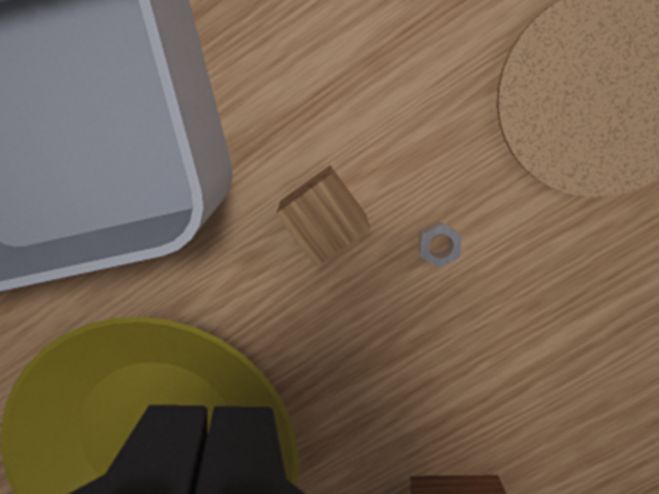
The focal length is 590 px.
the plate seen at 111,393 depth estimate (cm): 32.2
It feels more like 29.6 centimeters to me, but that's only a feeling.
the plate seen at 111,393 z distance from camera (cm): 32.2
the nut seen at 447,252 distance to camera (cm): 30
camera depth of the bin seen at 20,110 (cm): 28
